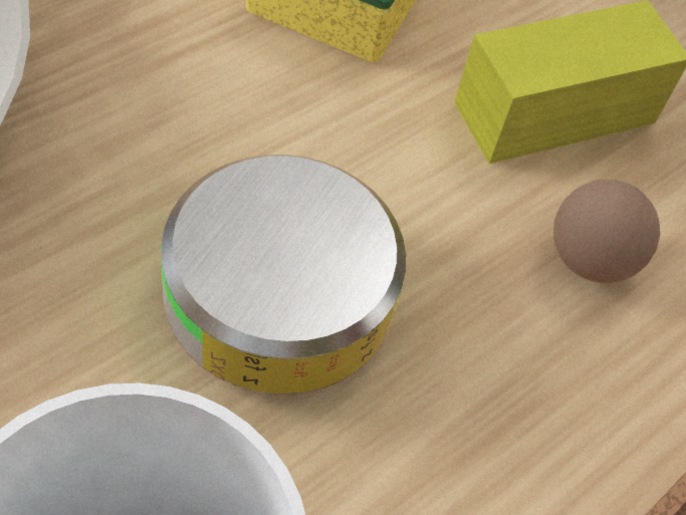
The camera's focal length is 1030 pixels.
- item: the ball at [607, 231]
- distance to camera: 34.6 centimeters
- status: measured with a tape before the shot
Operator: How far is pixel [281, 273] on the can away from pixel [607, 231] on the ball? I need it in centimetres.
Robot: 11.2 cm.
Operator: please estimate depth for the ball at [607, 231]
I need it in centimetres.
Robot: 34.6 cm.
